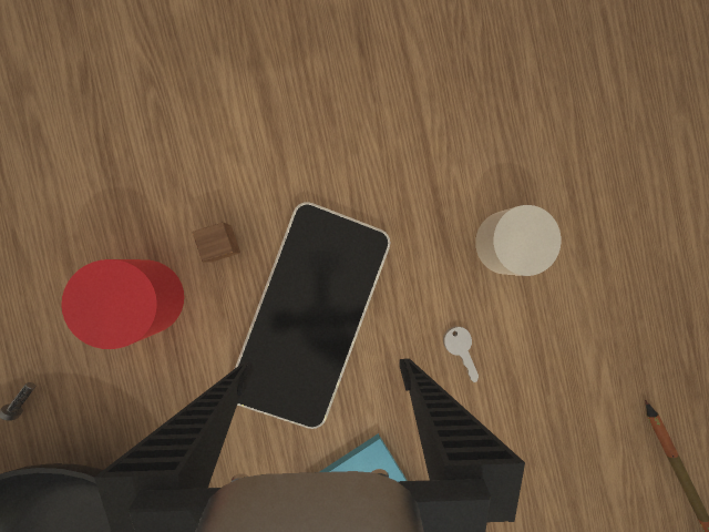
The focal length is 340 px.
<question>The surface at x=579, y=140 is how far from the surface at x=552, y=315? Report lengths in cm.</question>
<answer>~13.7cm</answer>
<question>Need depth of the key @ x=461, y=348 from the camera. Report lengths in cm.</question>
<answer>The depth is 25.2cm.</answer>
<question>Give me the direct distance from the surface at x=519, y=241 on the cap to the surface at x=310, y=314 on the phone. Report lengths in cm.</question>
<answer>15.1cm</answer>
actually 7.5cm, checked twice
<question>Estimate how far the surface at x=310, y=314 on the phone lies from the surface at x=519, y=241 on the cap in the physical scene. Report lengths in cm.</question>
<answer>The stated value is 7.5cm.</answer>
